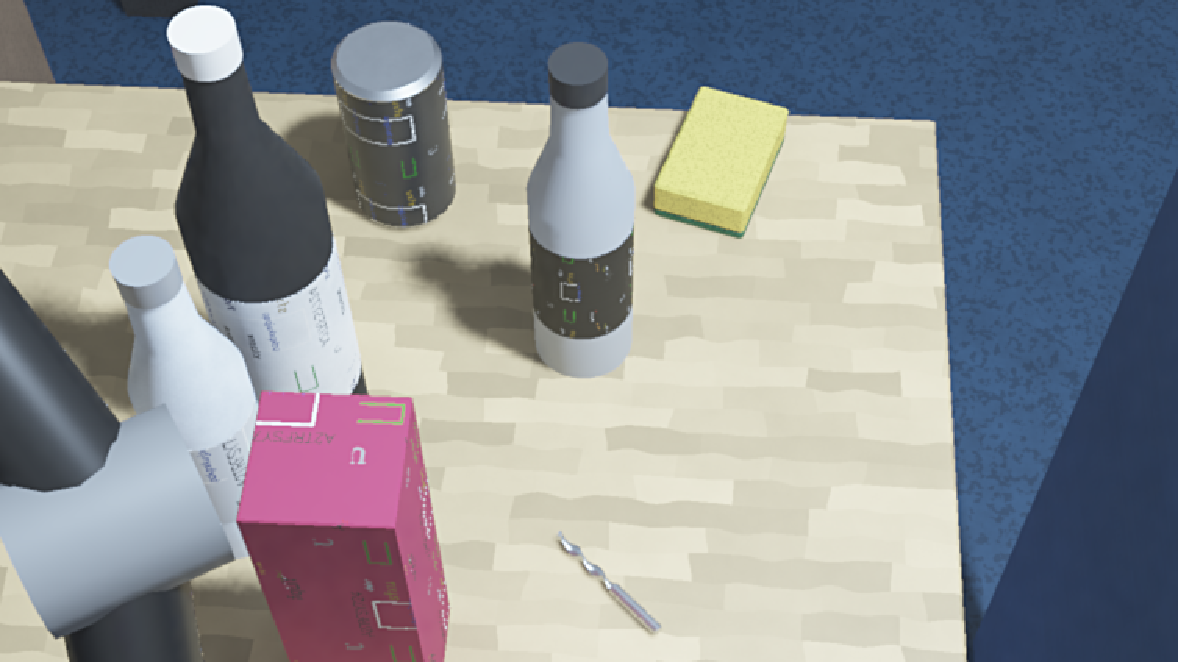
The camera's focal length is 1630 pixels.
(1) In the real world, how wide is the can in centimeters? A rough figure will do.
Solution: about 6 centimetres
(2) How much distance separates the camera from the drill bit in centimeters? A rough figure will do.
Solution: about 92 centimetres
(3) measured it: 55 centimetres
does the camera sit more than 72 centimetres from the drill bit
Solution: no
